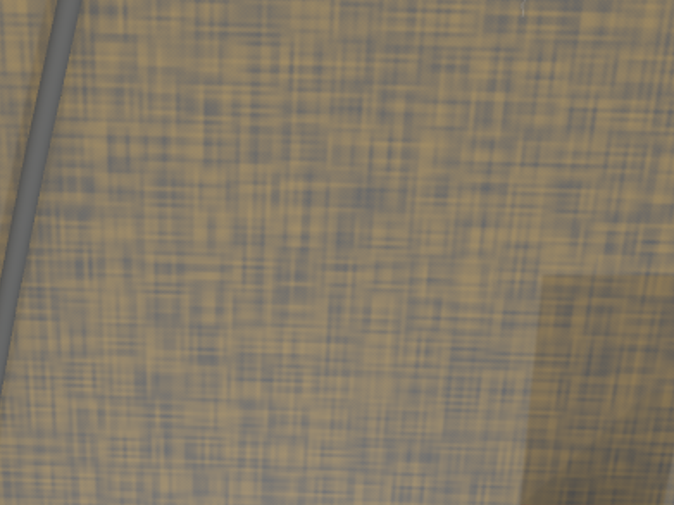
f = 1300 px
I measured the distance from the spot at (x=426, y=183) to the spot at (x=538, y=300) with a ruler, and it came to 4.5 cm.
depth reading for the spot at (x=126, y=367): 34.5 cm
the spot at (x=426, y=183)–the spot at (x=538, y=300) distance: 4.5 cm
